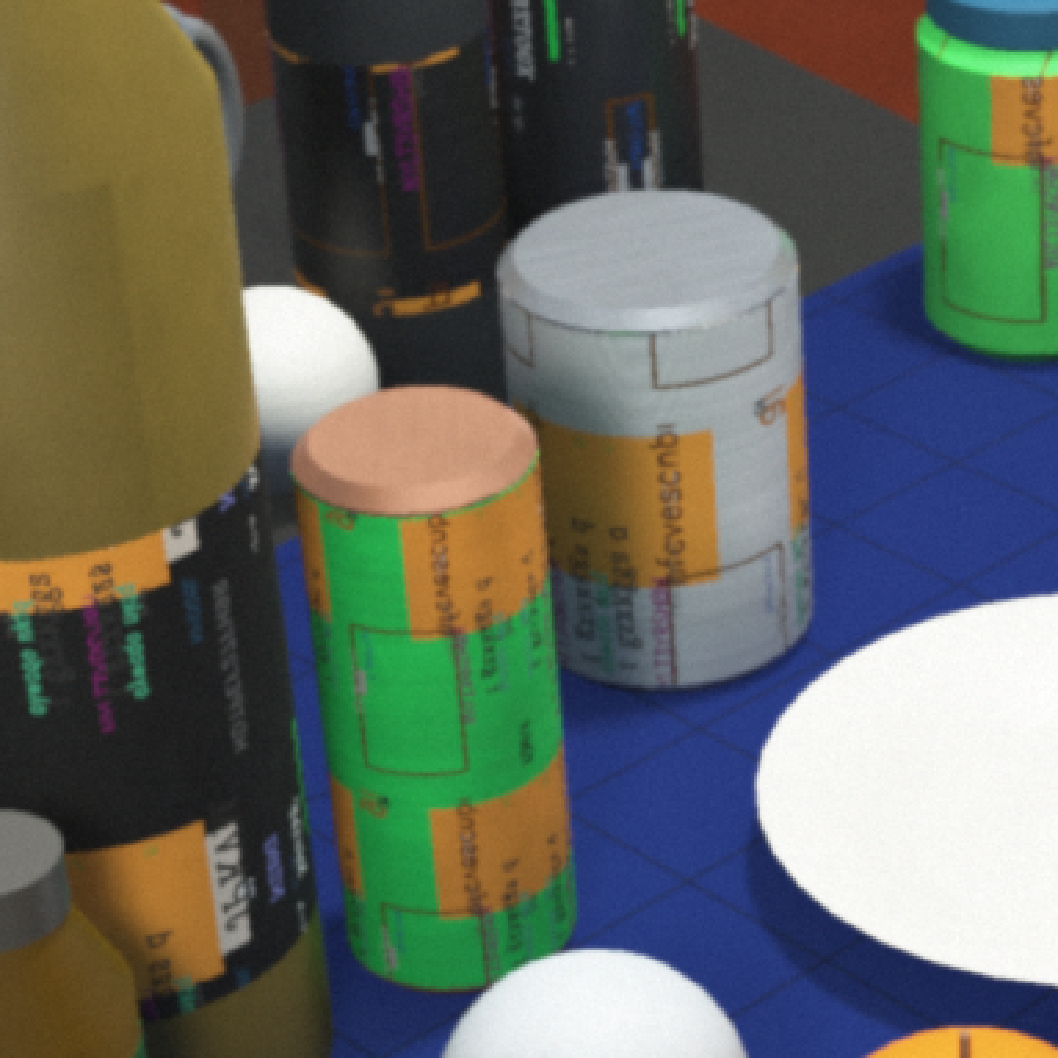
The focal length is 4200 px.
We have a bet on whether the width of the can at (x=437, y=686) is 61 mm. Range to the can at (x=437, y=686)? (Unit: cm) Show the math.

True span ≈ 5.3 cm
Endpoints: (318, 701), (557, 679)
Apparent span = sqrt((557 - 318)^2 + (701 - 679)^2) = 240 px
Depth = focal length * true span / apparent span = 4200 * 5.3 / 240 = 92.8 cm
